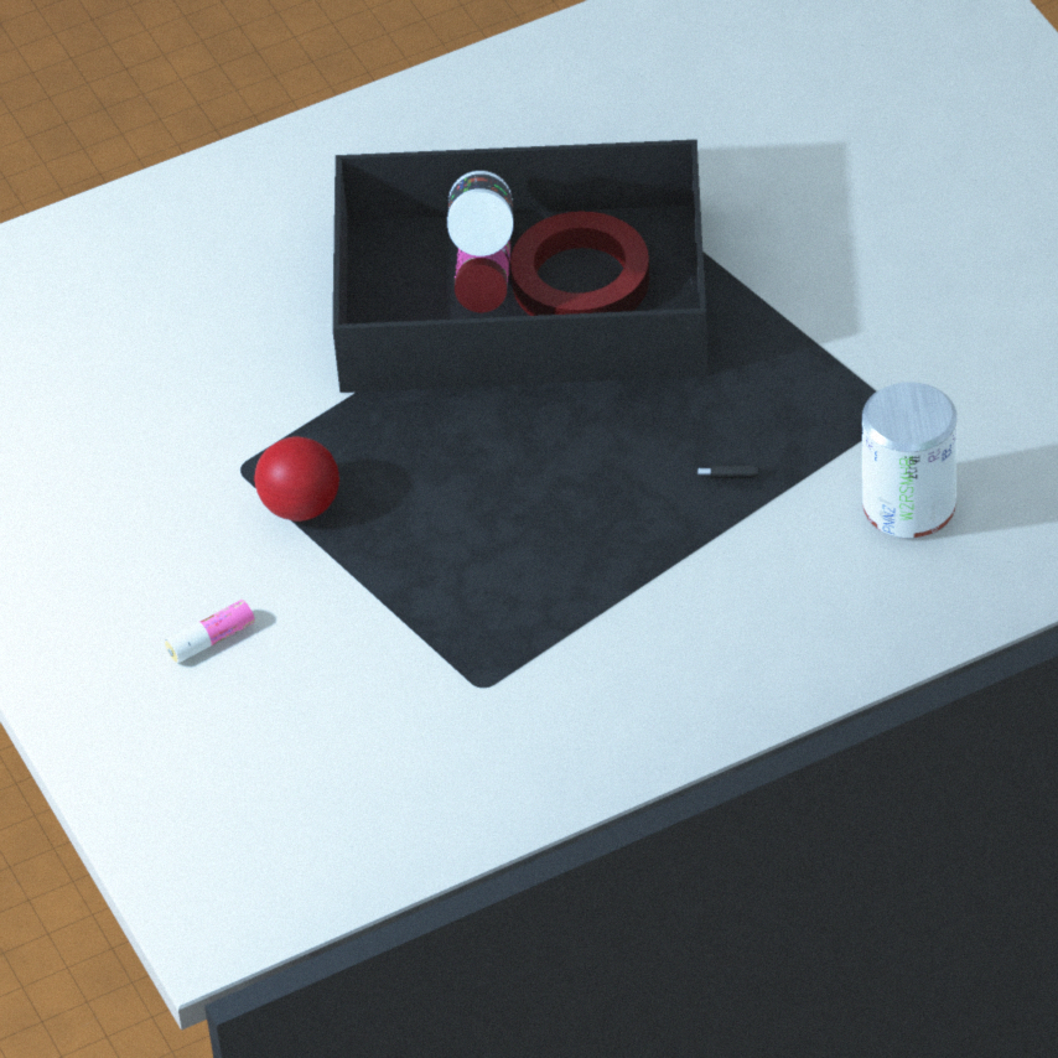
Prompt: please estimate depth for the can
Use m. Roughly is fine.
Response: That's 4 m.

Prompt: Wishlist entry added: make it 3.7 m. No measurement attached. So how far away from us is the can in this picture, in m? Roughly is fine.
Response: Around 4 m.

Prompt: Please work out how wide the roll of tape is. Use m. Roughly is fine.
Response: Looks like 0.1 m.

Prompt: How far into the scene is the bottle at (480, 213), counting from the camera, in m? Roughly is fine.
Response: Maybe 4.1 m.

